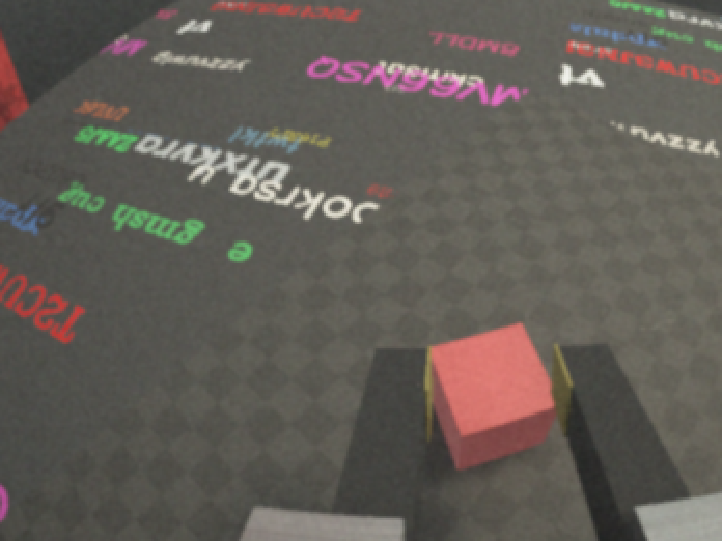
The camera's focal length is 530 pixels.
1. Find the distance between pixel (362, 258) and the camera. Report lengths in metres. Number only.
0.246
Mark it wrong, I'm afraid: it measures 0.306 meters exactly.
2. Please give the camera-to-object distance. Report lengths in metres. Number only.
0.306
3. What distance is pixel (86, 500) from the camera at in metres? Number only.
0.222
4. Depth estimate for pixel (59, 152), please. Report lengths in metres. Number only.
0.41
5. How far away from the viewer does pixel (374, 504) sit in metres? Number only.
0.105
